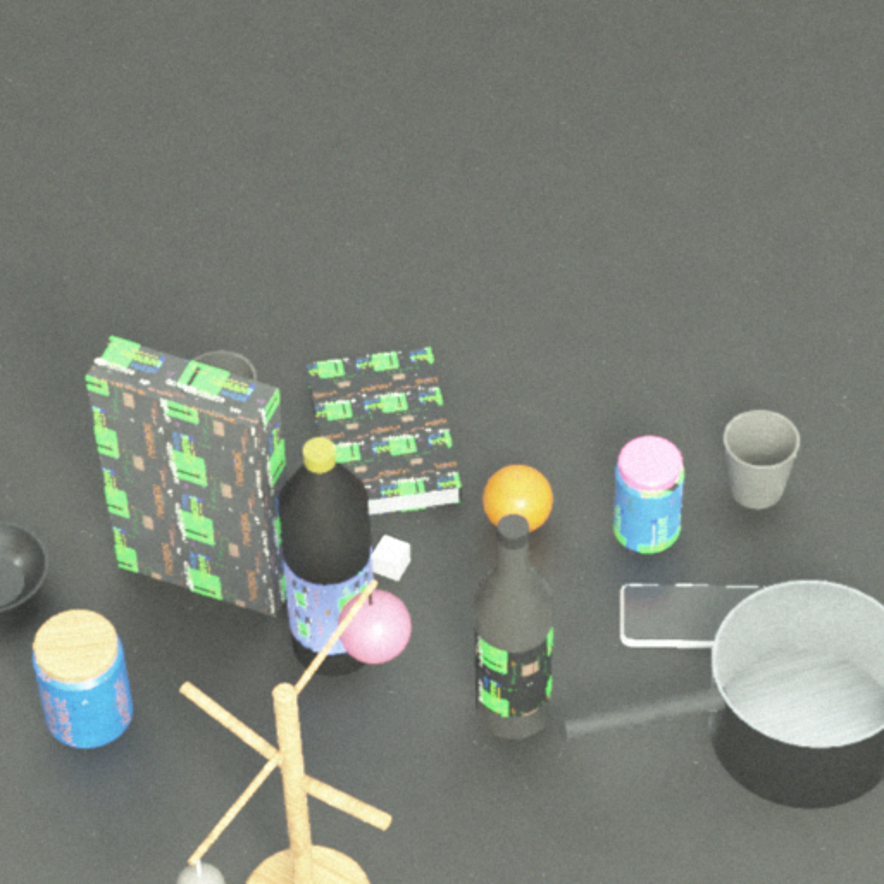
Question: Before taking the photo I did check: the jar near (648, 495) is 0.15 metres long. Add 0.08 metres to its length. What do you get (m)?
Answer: 0.23 metres

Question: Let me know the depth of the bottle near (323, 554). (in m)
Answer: 3.4 metres

